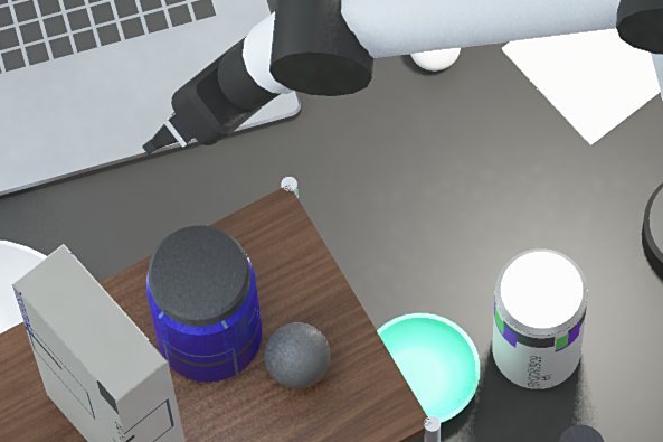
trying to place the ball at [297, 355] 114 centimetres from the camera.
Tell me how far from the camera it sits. 196 centimetres
